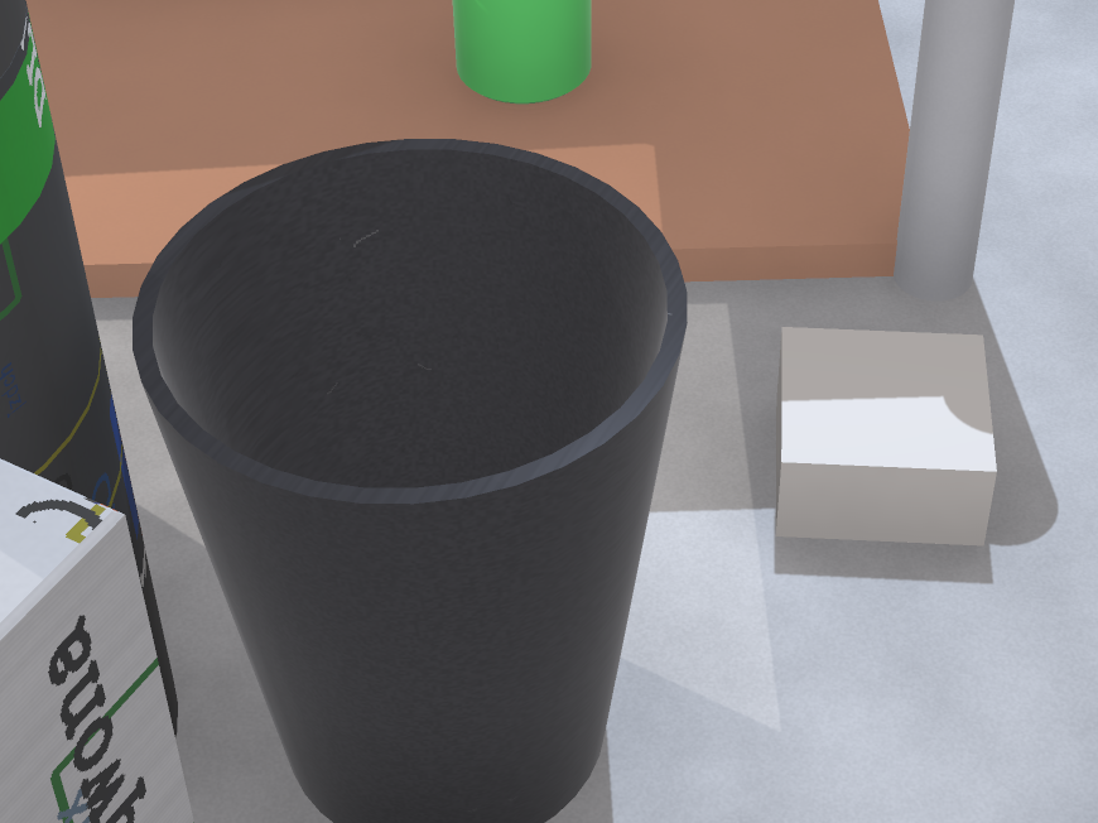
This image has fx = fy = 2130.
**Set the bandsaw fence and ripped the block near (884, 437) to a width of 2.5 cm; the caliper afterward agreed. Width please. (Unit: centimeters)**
2.5

